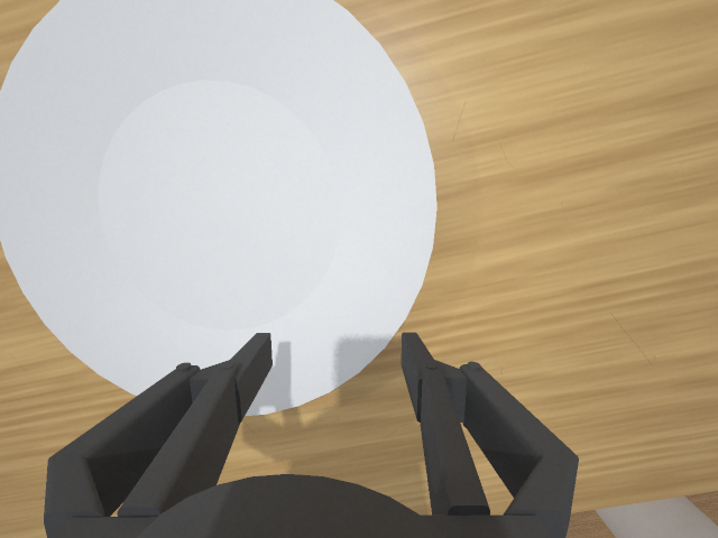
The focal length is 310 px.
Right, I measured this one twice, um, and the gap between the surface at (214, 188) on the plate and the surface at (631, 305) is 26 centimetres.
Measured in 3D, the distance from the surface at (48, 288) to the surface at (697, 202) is 38.4 centimetres.
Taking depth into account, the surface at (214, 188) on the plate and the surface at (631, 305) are 26 centimetres apart.
